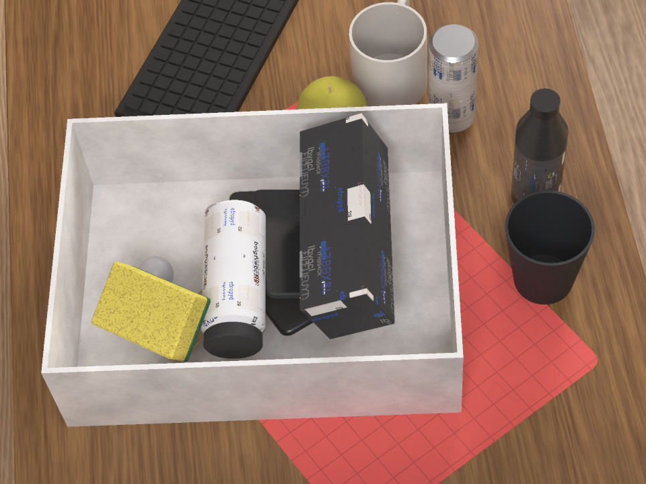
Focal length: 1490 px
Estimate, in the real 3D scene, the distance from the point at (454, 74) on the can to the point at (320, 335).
1 foot
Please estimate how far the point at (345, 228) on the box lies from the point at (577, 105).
1.3 feet
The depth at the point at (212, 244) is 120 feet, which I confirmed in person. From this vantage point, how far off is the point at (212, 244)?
It looks closer to 4.9 feet, so I'd double-check that 120 feet.
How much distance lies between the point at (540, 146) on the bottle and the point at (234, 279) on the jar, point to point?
1.1 feet
